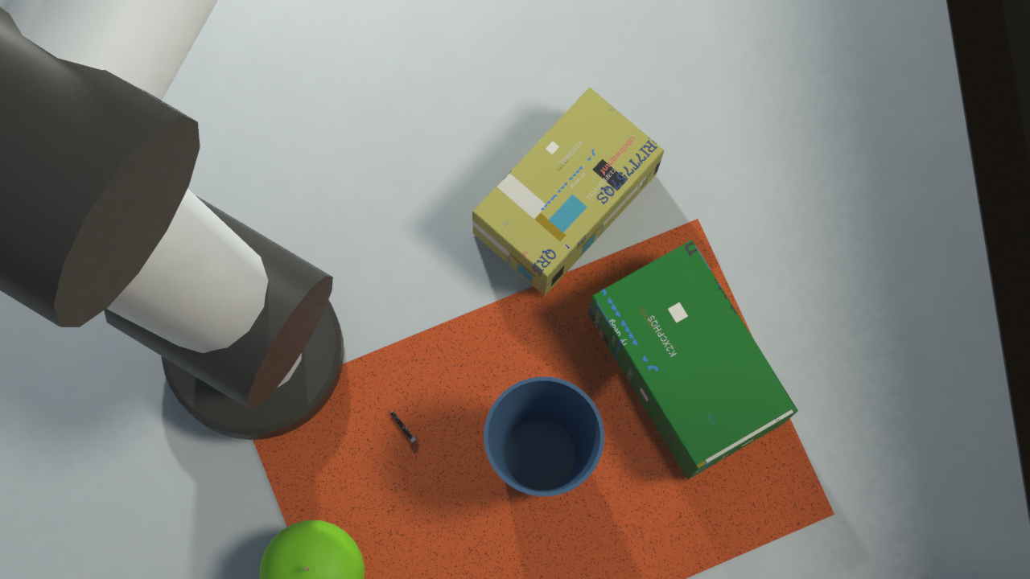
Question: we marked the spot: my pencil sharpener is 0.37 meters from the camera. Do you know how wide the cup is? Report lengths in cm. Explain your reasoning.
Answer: Distance ≈ 126.4 cm
Endpoints: (484, 436), (603, 436)
Apparent size = 603 − 484 = 119 px
Focal length ≈ 1740 px
Real size = distance × apparent size ÷ focal length = 126.4 × 119 ÷ 1740 = 8.6 cm
